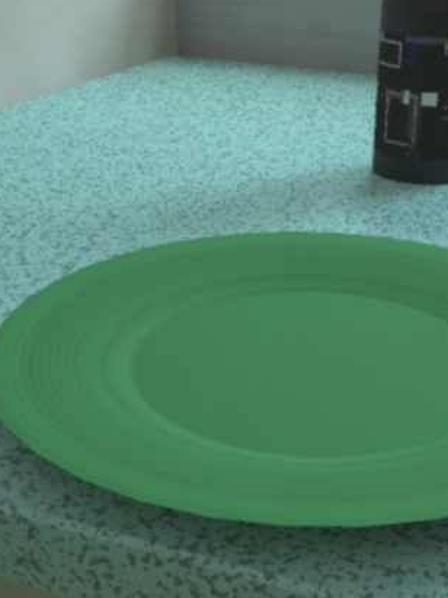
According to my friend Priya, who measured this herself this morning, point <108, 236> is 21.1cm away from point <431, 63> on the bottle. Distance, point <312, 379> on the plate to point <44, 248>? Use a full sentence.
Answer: A string stretched from point <312, 379> on the plate to point <44, 248> would measure 19cm.
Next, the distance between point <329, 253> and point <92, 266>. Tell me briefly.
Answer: Going straight from point <329, 253> to point <92, 266> covers 10.6cm.
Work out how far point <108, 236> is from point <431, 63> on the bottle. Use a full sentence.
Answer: Taking depth into account, point <431, 63> on the bottle and point <108, 236> are 21.1cm apart.
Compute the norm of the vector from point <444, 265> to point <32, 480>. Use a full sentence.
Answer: The vector from point <444, 265> to point <32, 480> has a length of 21.3cm.
